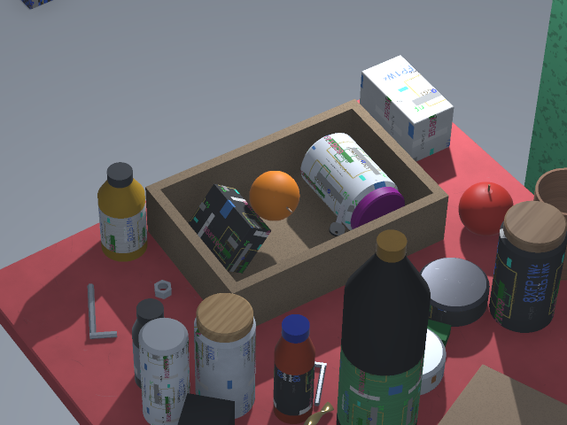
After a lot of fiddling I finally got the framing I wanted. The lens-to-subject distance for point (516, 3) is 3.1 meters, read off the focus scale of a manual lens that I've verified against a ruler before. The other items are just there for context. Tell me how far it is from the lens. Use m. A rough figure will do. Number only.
3.1
